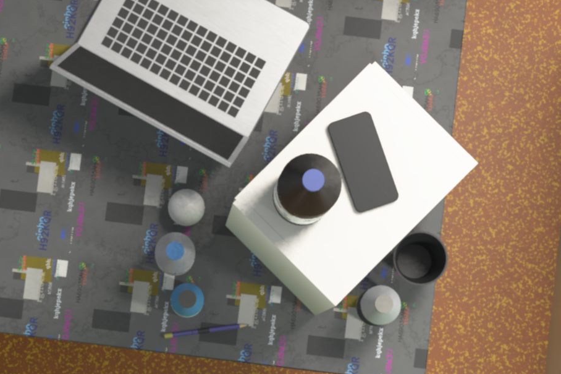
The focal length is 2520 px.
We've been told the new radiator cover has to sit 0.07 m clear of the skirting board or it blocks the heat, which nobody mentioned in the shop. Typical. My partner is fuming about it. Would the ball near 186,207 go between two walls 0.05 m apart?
No.
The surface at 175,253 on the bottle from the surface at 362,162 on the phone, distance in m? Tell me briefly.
About 0.48 m, straight-line.
